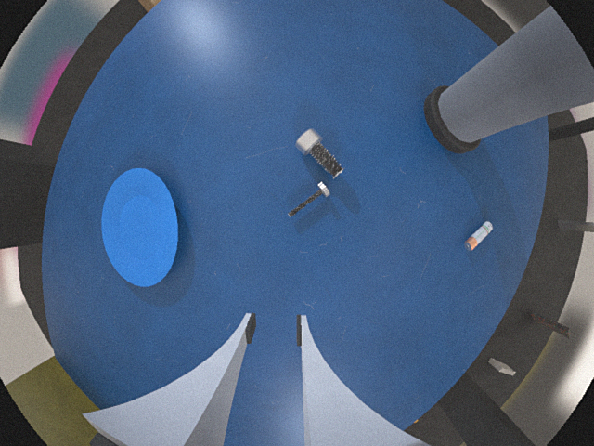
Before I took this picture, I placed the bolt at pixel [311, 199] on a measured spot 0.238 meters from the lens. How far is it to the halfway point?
That would be 0.119 meters.

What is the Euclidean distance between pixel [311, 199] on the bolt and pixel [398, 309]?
Straight line: 0.198 meters.

